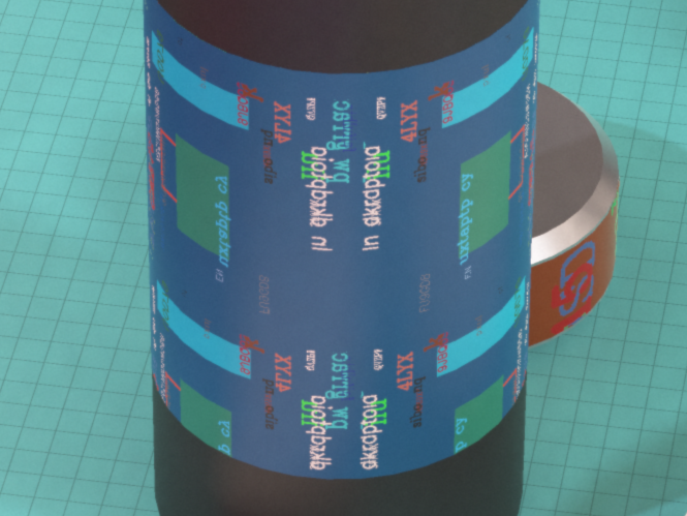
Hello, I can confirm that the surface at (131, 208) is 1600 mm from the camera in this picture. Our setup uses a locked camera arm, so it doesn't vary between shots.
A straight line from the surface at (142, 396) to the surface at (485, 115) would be 199 mm long.
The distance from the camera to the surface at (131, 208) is 1600 mm.
